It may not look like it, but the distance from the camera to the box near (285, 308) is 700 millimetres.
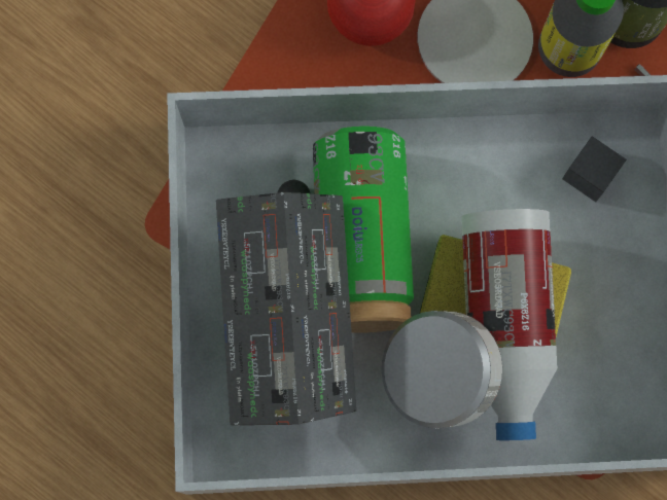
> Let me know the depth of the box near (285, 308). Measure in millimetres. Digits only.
700
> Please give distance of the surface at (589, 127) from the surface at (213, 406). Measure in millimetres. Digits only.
275
